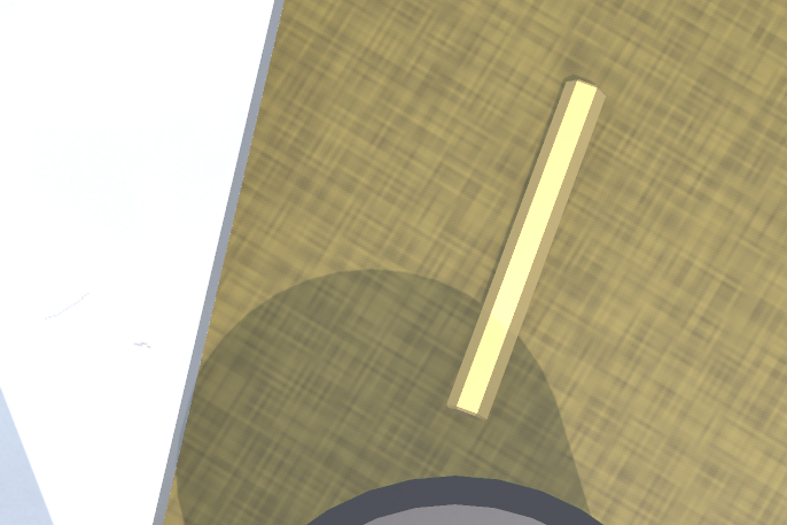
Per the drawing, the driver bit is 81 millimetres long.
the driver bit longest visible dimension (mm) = 81
